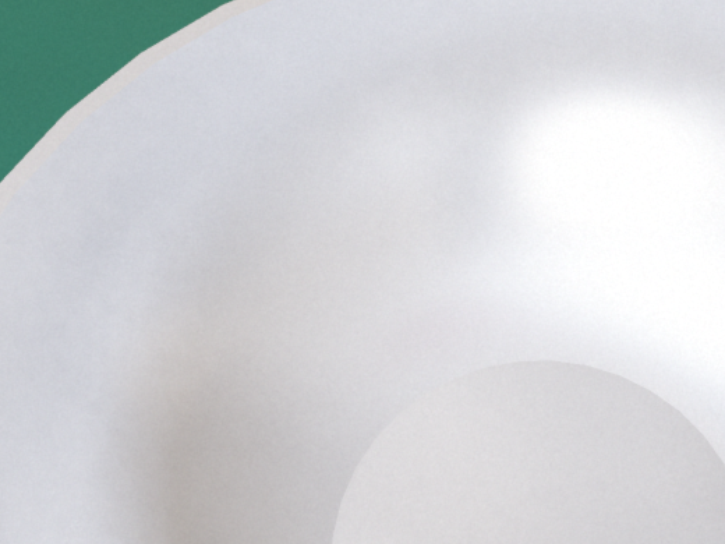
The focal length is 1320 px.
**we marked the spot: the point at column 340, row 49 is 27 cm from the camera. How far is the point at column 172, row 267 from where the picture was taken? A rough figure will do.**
27 cm

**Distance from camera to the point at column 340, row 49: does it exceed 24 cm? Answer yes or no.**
Yes

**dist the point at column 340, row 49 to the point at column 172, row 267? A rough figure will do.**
6 cm

